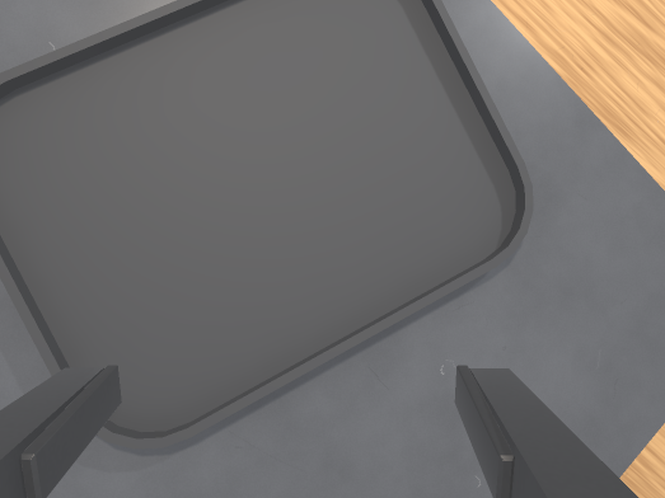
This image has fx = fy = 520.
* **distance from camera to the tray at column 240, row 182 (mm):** 263
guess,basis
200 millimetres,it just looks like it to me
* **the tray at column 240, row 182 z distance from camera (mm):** 263
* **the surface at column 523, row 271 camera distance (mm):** 284
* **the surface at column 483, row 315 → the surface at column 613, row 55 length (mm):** 171
